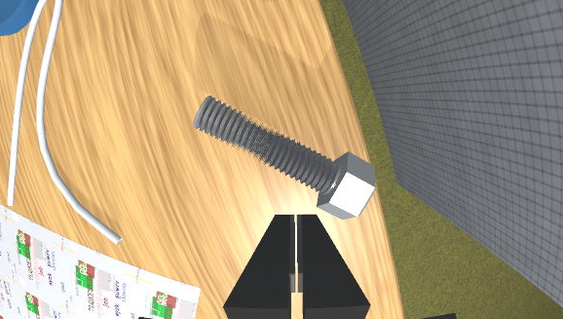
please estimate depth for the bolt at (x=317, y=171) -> 15.7 centimeters
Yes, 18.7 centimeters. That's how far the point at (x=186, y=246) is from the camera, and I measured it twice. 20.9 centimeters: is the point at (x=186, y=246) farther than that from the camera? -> no
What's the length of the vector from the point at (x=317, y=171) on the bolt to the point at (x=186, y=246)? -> 10 centimeters
